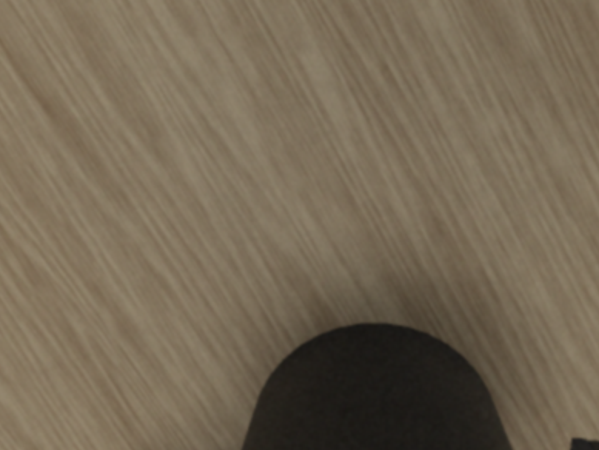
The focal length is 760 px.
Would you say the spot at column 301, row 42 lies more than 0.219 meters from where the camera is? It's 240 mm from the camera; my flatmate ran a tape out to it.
yep
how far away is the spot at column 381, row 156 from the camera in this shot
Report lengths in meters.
It's 0.245 meters away.
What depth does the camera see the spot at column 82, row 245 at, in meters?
The depth is 0.259 meters.
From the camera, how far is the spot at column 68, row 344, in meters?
Depth: 0.266 meters.
